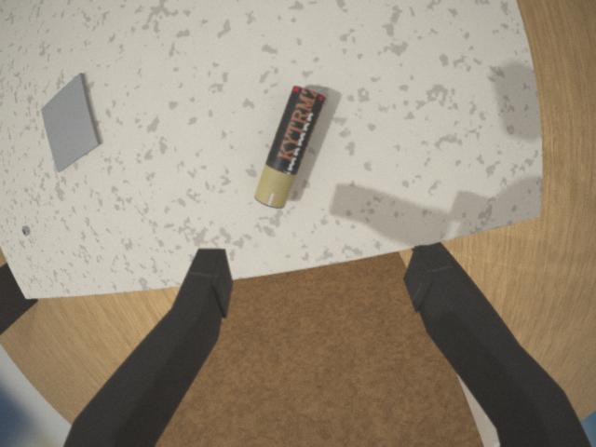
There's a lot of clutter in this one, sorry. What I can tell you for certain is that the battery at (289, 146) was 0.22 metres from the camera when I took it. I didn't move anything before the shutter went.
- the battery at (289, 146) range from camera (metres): 0.22
